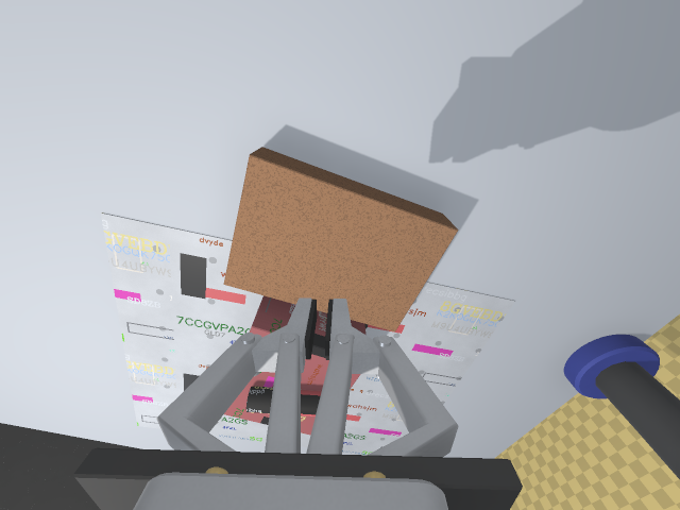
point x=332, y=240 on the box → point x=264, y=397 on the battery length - 15.1 cm
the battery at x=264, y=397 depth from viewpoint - 24.2 cm
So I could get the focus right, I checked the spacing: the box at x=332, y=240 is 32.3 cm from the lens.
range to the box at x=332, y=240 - 32.3 cm
